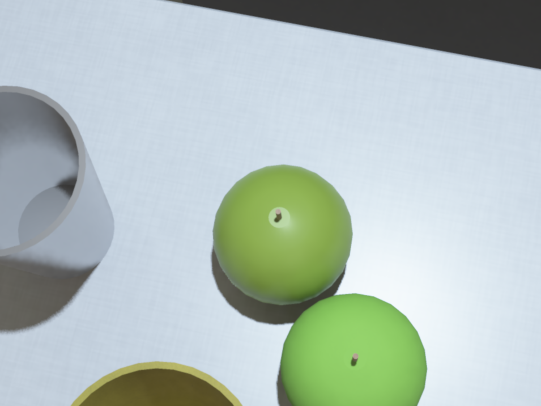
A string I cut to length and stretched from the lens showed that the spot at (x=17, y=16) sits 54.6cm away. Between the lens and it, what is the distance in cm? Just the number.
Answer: 54.6
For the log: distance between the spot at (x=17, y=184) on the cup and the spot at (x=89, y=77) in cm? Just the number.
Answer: 8.3
